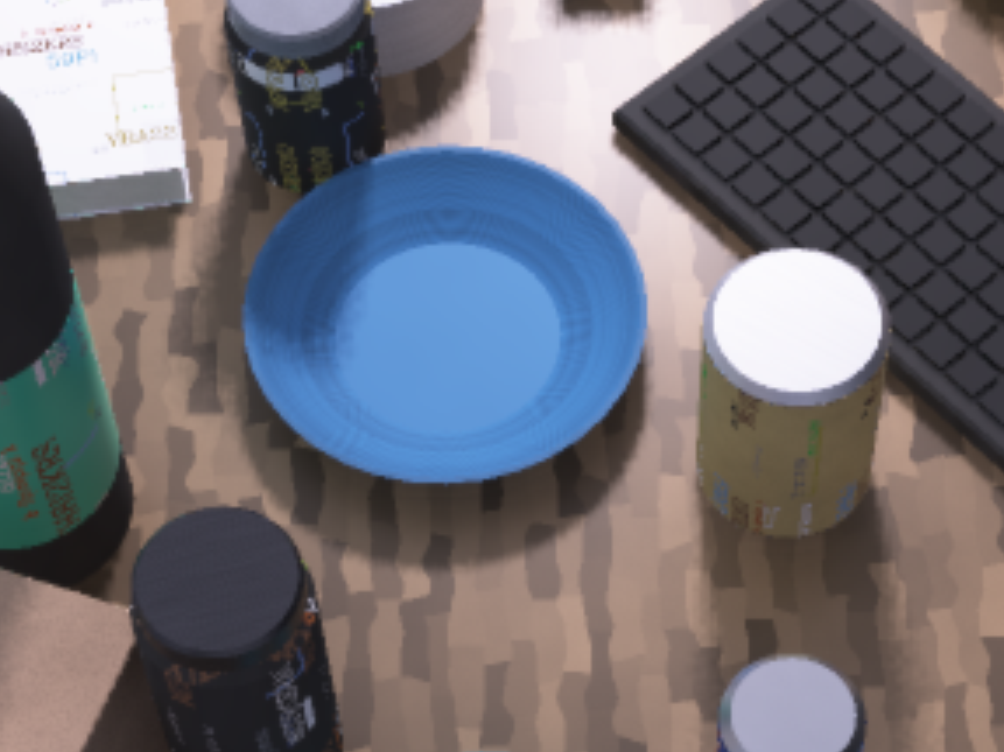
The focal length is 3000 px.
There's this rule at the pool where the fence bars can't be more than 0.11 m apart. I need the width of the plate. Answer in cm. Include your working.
Distance ≈ 127.8 cm
Opposite edges: (243, 314), (645, 314)
Size in the image = 645 - 243 = 402 px
True size = distance · size in the image / focal length = 127.8 · 402 / 3000 = 17.1 cm
